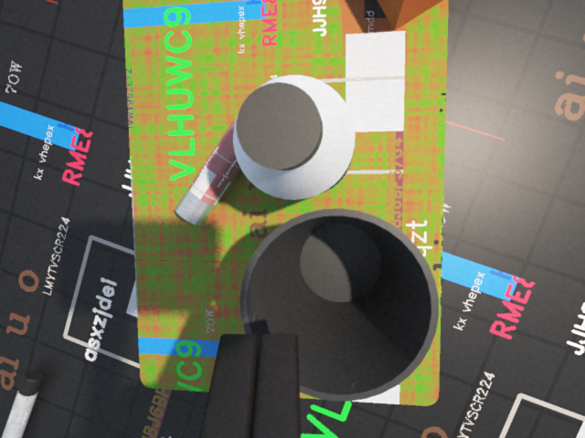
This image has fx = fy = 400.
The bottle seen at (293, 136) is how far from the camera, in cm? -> approximately 14 cm
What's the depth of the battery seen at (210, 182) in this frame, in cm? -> approximately 25 cm
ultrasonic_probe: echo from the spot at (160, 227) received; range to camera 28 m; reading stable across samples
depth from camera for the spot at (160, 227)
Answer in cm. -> It looks closer to 28 cm, so I'd double-check that 28 m.
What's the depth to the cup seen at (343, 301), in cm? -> approximately 26 cm
